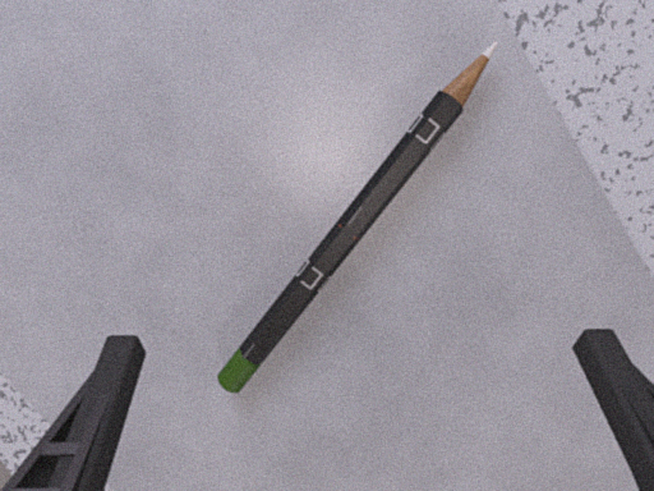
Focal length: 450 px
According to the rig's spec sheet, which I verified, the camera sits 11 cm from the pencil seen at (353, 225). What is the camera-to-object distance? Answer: It's 11 cm, as stated.
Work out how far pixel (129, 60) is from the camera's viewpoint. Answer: The depth is 10.8 cm.
